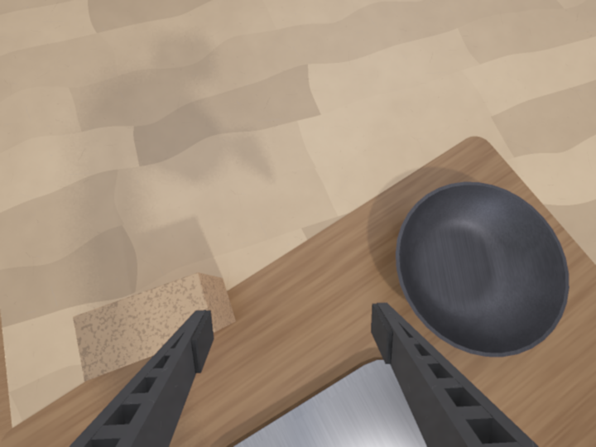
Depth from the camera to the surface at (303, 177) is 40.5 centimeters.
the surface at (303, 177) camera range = 40.5 centimeters
